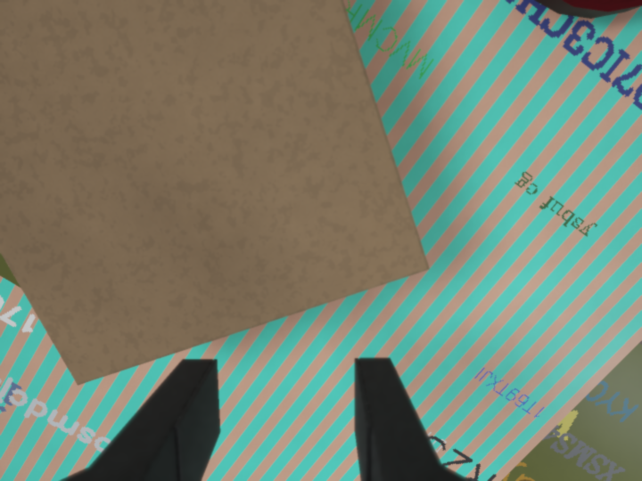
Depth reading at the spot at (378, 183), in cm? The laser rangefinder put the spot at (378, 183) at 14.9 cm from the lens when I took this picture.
14.9 cm
